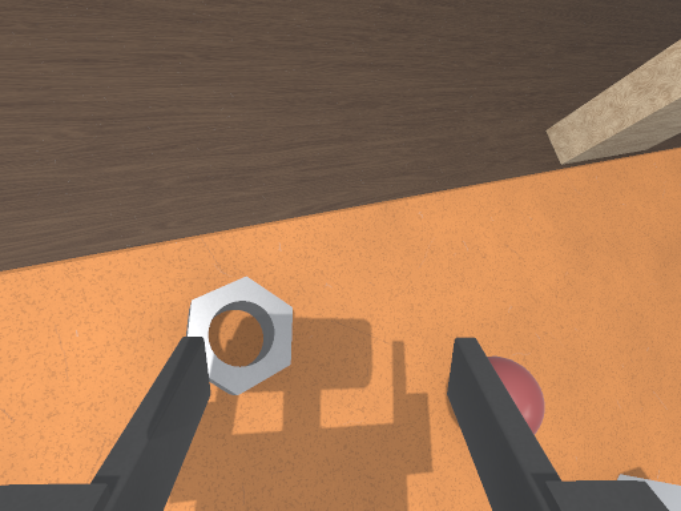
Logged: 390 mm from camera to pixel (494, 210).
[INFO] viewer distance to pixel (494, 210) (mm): 390
